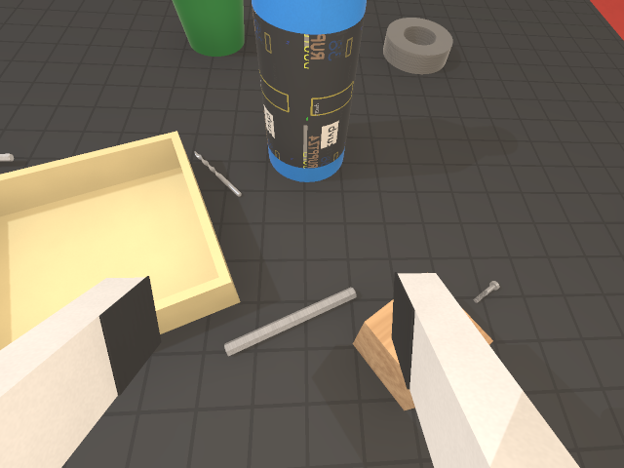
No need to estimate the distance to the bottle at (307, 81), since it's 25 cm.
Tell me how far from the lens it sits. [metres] 0.25 m.
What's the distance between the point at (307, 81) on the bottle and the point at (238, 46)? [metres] 0.258 m.
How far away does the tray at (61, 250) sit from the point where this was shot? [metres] 0.299 m.
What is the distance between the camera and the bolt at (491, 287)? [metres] 0.287 m.
